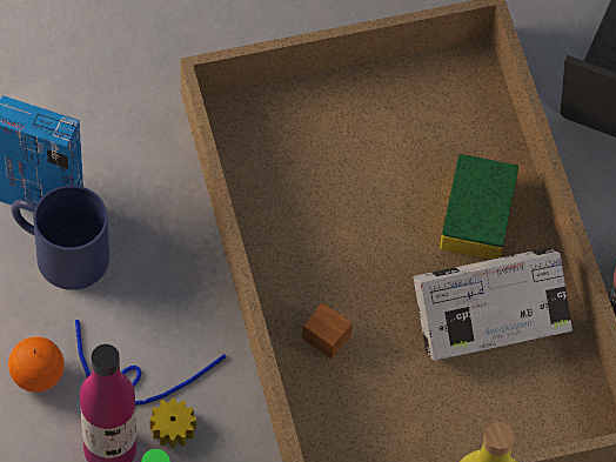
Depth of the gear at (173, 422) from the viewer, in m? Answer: 3.28
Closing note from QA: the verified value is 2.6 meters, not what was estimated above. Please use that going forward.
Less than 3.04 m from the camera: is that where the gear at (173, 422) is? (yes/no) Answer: Yes
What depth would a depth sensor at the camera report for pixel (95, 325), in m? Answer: 2.66
